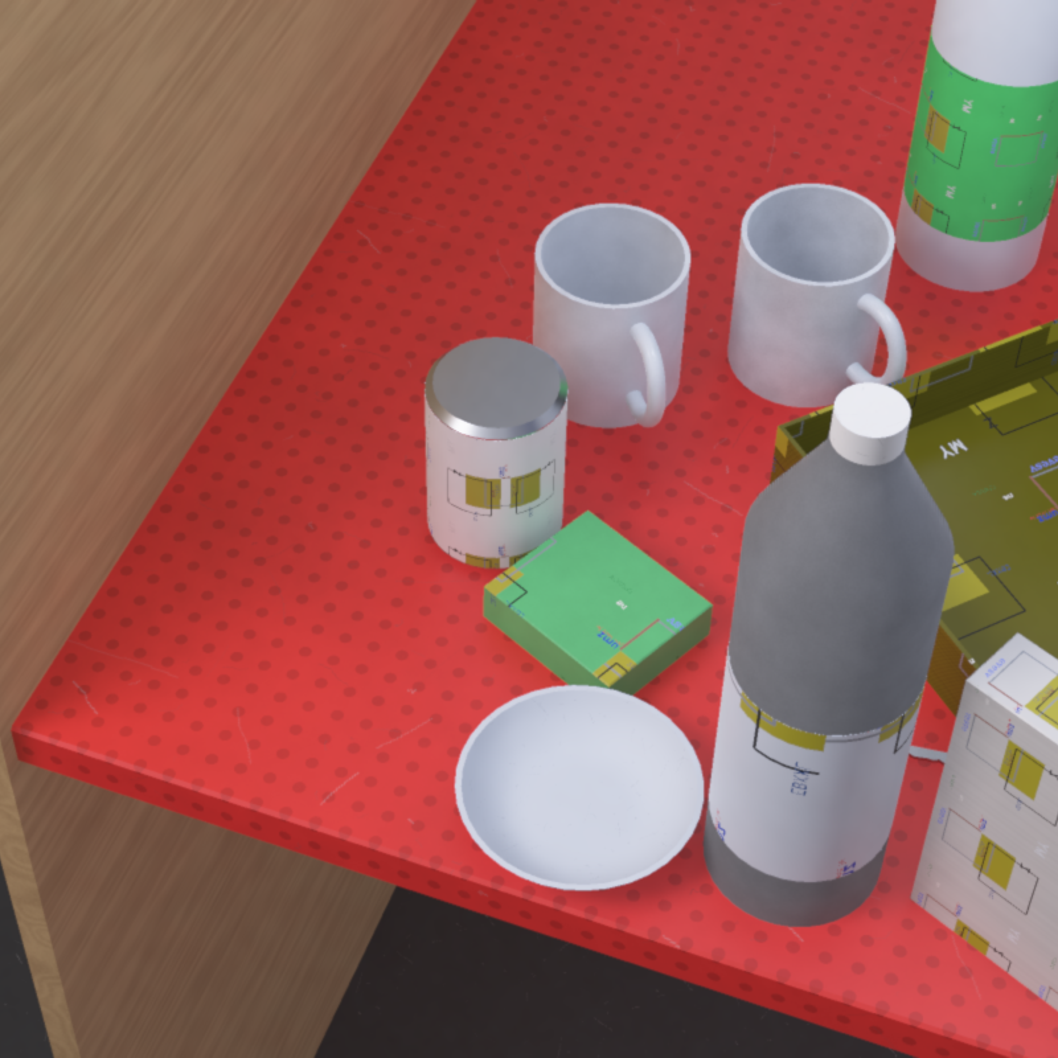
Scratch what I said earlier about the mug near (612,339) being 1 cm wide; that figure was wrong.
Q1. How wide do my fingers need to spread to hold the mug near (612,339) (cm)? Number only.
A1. 8.3

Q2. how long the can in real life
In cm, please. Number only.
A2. 12.6

